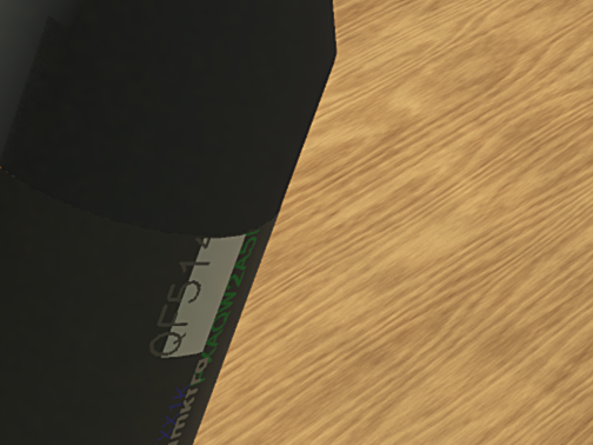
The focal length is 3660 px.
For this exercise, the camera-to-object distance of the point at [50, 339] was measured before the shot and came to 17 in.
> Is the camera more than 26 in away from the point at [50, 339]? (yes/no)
No
